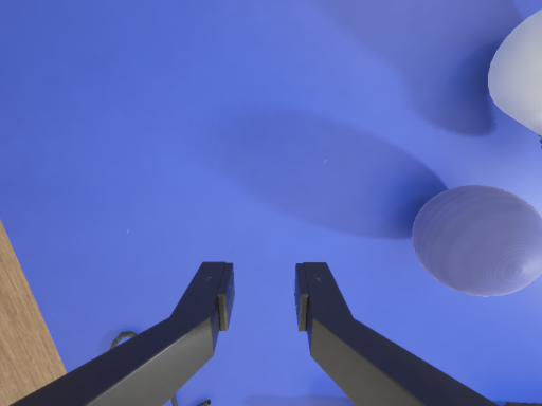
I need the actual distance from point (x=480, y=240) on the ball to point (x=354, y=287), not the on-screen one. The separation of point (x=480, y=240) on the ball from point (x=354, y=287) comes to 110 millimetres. It's 110 millimetres.
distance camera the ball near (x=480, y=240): The camera is 145 millimetres from the ball near (x=480, y=240).
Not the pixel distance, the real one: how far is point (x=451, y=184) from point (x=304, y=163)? It comes to 110 millimetres.
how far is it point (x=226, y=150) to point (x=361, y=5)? 123 millimetres
